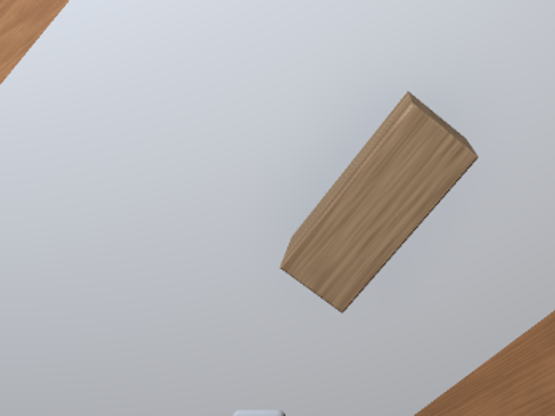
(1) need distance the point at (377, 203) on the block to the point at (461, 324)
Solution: 99 millimetres
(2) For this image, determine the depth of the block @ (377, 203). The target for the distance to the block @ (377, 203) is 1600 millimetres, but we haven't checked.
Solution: 270 millimetres
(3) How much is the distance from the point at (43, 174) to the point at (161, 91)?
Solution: 74 millimetres
